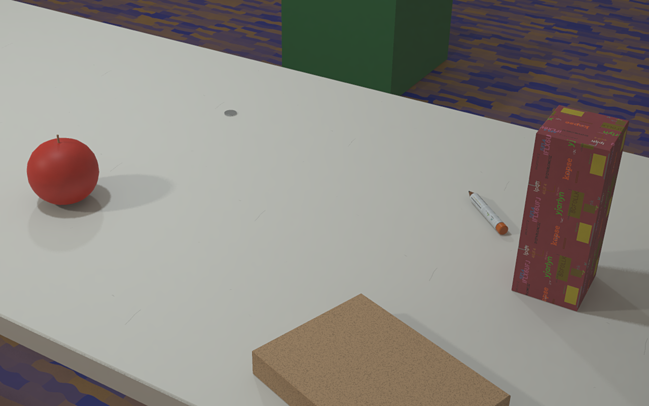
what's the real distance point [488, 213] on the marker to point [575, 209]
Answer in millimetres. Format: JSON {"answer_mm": 199}
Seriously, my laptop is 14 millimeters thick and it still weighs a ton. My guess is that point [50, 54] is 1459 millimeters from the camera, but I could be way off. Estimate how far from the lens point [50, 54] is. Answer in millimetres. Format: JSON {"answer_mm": 1468}
